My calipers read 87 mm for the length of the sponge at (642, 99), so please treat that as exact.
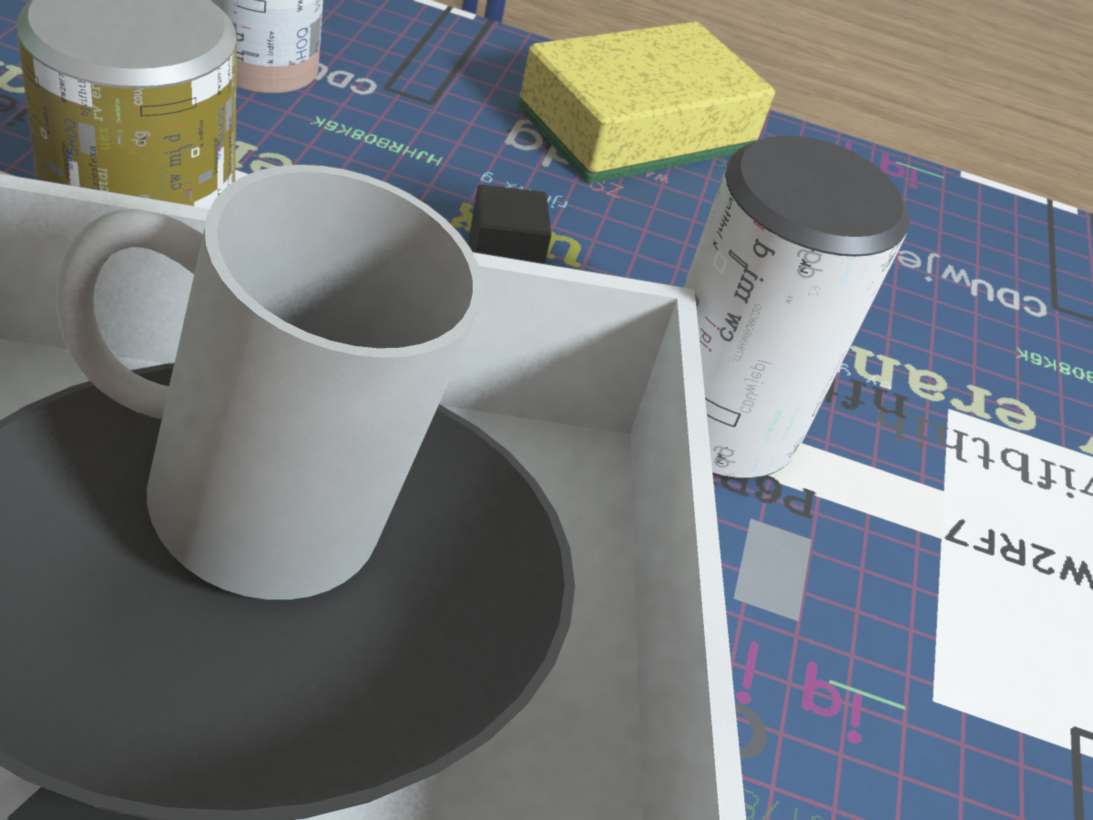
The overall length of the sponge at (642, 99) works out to 87 mm.
